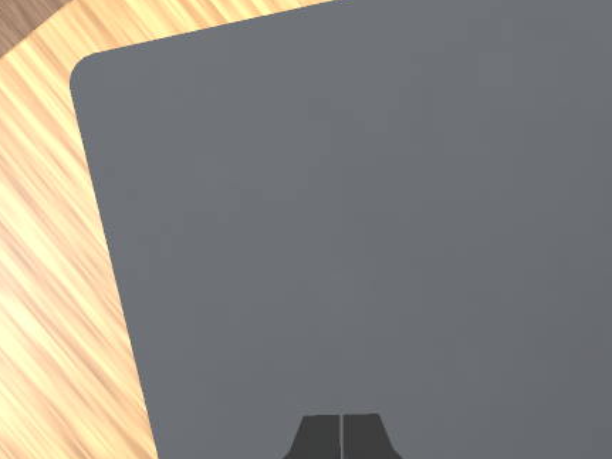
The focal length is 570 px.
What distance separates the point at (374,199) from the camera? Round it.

The depth is 24cm.

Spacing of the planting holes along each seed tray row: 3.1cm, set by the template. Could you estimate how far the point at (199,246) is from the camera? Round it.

The depth is 25cm.

